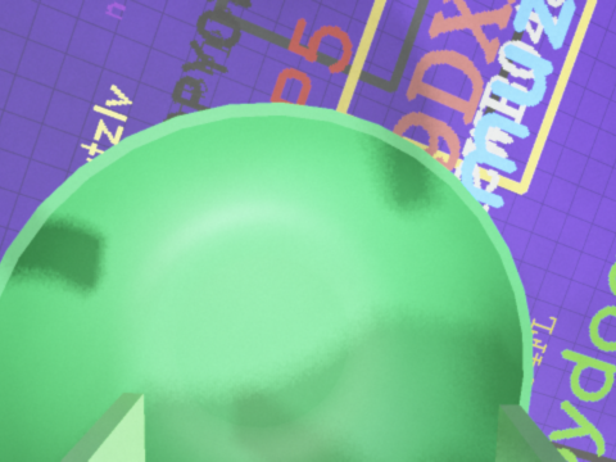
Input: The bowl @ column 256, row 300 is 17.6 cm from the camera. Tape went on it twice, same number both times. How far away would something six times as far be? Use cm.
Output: It works out to 105.6 cm.
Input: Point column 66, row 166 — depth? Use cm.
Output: 16.6 cm.
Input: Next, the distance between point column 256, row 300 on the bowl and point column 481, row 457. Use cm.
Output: It comes to 8.8 cm.
